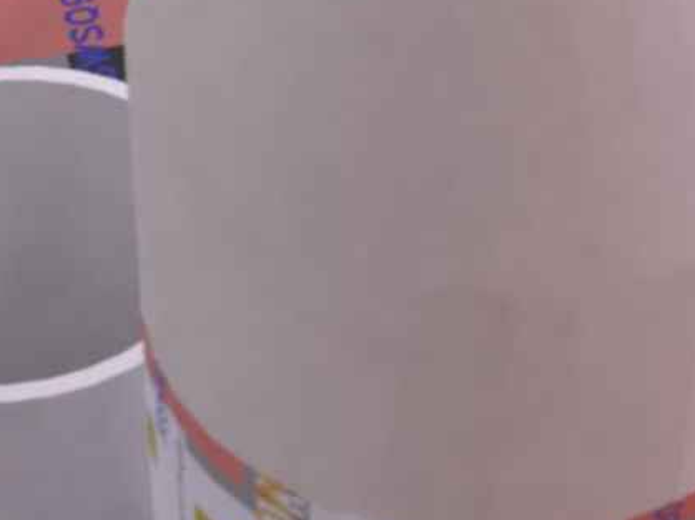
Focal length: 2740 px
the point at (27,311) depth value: 0.454 metres
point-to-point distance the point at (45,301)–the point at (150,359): 0.155 metres
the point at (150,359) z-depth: 0.3 metres
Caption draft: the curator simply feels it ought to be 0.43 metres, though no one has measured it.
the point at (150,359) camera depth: 0.3 metres
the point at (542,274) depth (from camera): 0.253 metres
